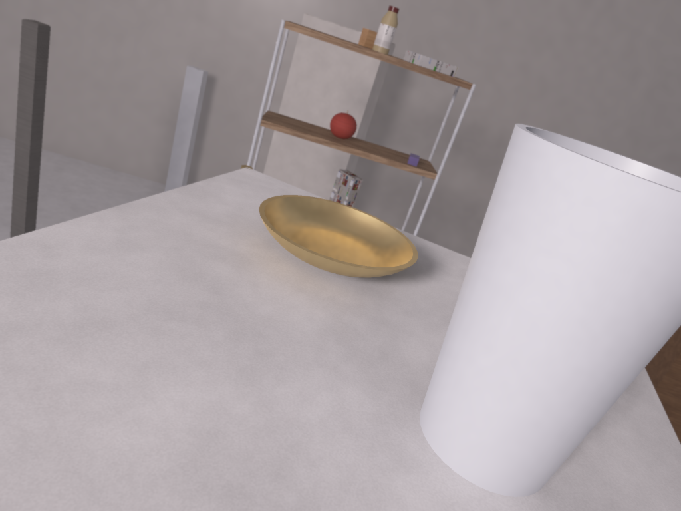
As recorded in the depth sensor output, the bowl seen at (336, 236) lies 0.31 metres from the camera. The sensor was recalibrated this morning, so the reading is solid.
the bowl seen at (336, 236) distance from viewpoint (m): 0.31
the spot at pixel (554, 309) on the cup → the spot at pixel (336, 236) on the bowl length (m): 0.187
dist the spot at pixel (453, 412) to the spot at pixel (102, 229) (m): 0.176
